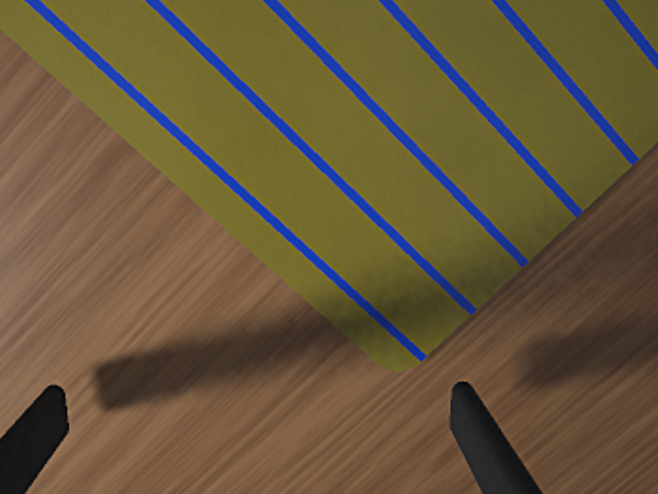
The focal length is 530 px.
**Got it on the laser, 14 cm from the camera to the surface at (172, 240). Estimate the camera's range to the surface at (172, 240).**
Using the given value, 14 cm.

